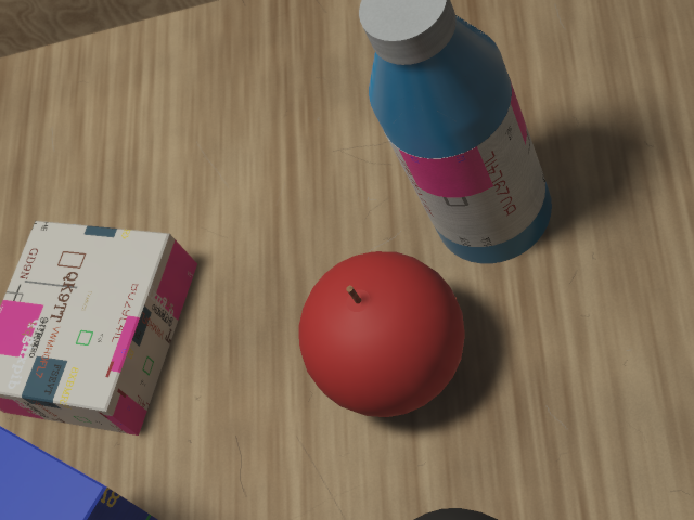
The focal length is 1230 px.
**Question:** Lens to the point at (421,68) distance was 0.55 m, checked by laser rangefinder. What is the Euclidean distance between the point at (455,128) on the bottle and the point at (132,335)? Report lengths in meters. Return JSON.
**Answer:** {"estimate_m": 0.229}

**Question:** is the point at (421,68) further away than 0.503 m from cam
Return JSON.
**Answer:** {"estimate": true}

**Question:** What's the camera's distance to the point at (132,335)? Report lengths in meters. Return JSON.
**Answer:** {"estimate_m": 0.684}

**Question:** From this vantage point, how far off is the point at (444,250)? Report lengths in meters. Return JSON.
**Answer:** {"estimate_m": 0.692}

